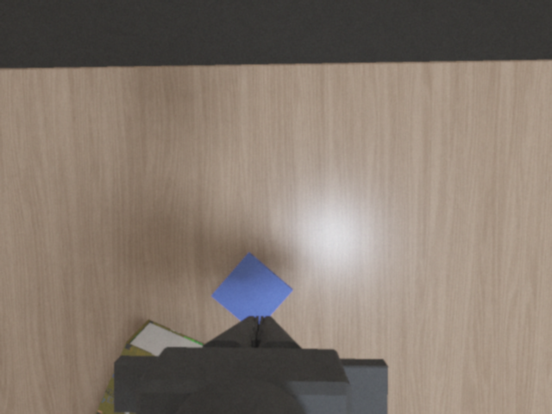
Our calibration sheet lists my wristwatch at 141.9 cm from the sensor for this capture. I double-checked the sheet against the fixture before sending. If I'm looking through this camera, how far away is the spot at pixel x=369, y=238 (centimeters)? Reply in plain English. The scene depth at the spot at pixel x=369, y=238 is 22.8 cm.
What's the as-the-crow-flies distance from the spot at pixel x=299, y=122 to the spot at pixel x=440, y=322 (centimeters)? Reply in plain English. The distance from the spot at pixel x=299, y=122 to the spot at pixel x=440, y=322 is 20.3 cm.
